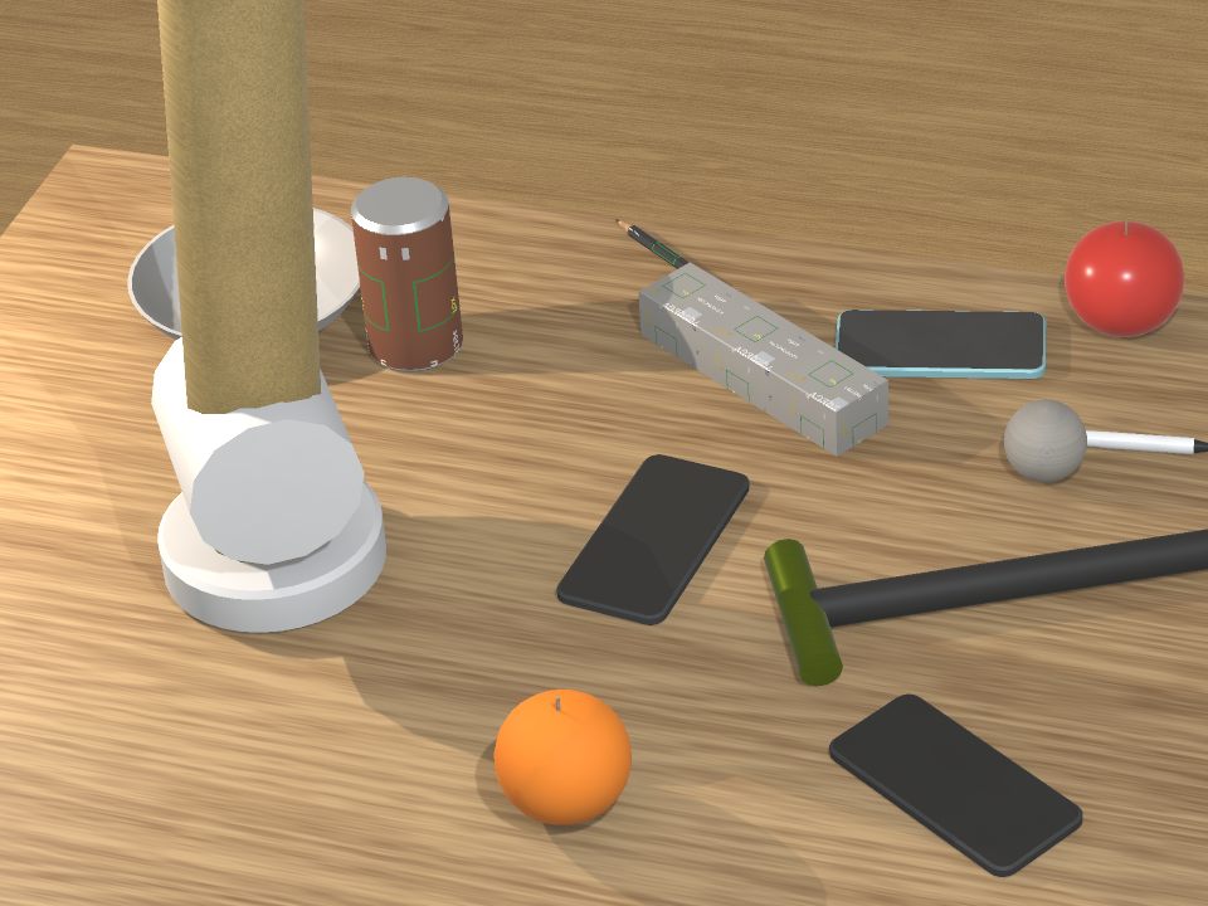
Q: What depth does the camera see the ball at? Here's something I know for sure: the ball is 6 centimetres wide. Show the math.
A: Real span = 6.0 cm (your figure)
Edges: (1004, 441), (1086, 441)
Span in the image = 1086 - 1004 = 82 px
Focal length: about 3440 px
Depth = focal length * real span / span in the image = 3440 * 6.0 / 82 = 251.7 cm
